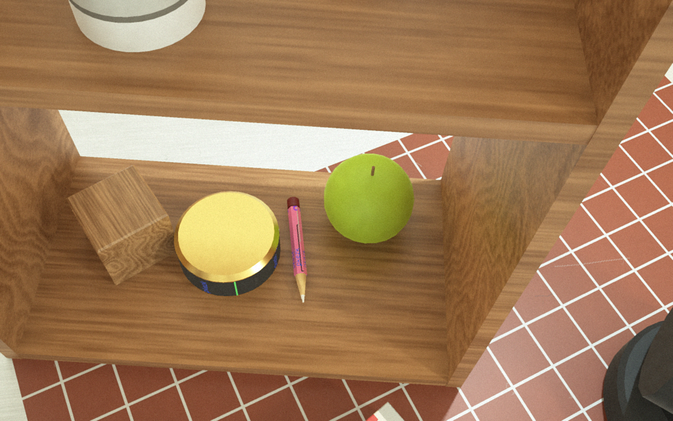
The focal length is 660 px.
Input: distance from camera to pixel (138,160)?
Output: 61.1 centimetres
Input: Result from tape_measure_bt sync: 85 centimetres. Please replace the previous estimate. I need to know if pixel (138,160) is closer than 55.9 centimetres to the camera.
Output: no
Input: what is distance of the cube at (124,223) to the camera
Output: 70.6 centimetres
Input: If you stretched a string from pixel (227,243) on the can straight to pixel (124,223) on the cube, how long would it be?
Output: 11.2 centimetres
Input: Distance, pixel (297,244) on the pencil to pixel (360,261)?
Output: 7.7 centimetres
